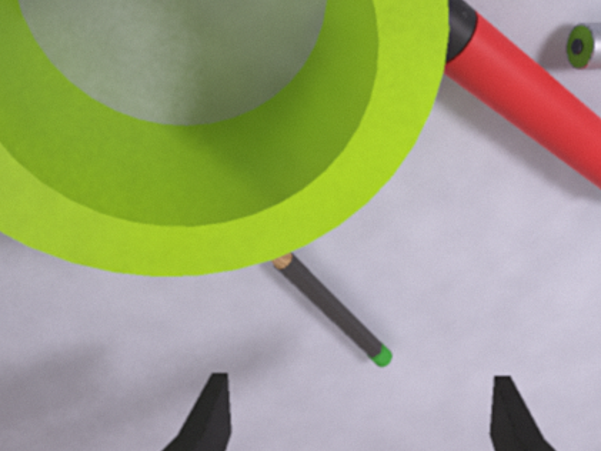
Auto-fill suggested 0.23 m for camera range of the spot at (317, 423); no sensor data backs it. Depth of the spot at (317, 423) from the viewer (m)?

0.28 m or so.

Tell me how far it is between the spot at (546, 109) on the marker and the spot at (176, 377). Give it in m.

Around 0.169 m, point to point.

